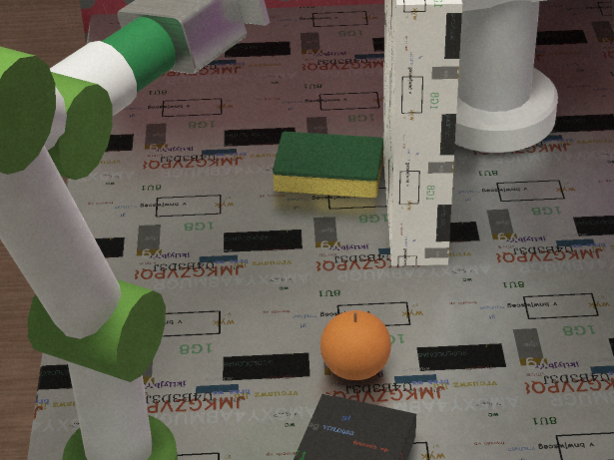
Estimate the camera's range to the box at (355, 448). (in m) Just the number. 1.113
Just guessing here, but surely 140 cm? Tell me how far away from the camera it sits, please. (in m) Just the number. 1.113
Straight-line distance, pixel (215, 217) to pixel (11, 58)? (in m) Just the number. 0.618
